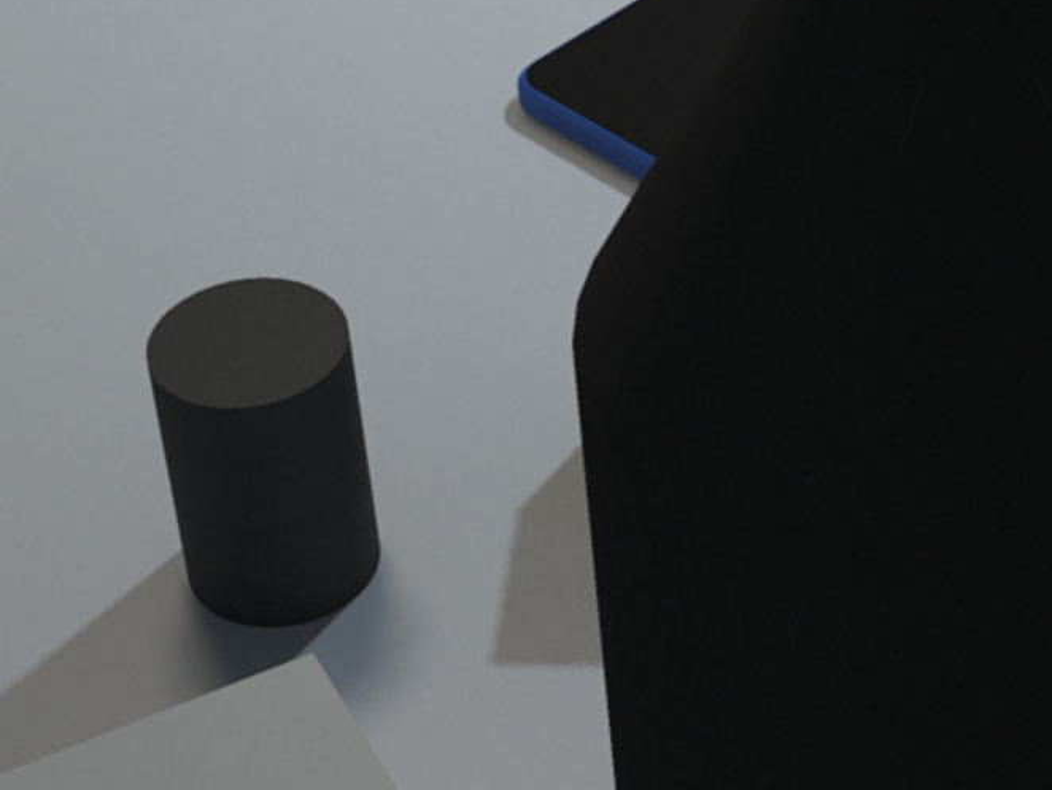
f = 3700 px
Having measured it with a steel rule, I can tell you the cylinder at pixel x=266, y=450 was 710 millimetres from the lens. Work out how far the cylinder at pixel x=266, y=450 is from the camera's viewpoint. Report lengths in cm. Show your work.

Distance ~ 71.0 cm (as stated)
So the depth is 71.0 cm.
